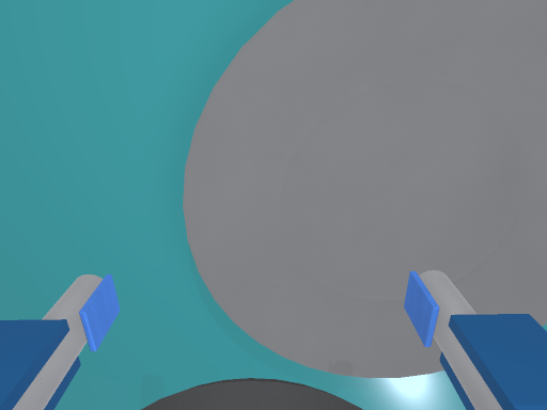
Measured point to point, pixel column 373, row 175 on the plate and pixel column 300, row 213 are 5 cm apart.
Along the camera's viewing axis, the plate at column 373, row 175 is 20 cm out.
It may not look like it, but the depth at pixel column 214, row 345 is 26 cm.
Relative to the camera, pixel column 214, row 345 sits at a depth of 26 cm.
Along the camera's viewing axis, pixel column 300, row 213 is 21 cm out.
